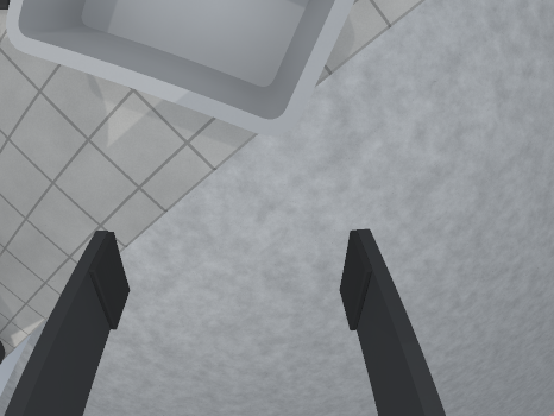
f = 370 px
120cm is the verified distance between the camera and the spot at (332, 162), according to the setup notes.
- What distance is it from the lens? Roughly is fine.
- 120cm
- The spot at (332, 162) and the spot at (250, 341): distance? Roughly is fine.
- 93cm
